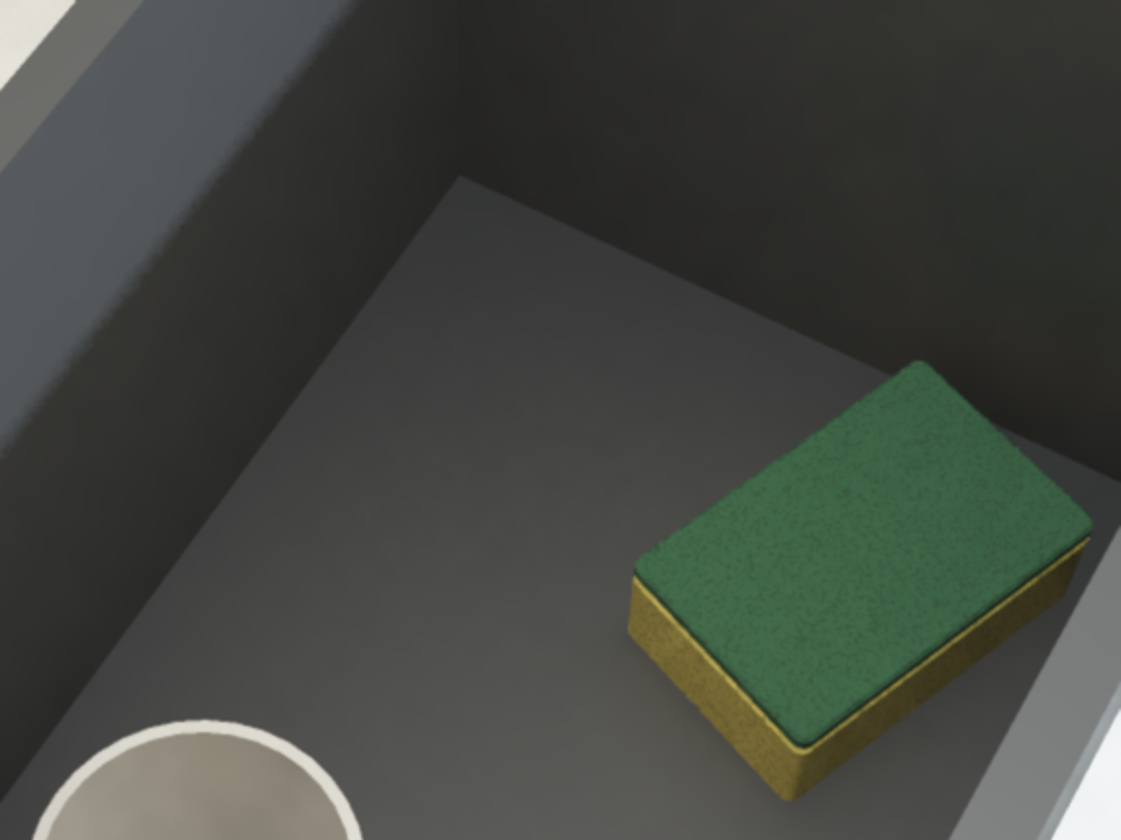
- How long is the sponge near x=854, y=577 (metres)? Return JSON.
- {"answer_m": 0.111}
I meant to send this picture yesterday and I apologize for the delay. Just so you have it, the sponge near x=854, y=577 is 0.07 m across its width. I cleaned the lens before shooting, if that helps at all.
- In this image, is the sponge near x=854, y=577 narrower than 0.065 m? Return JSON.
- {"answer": false}
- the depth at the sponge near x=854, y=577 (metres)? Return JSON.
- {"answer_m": 0.637}
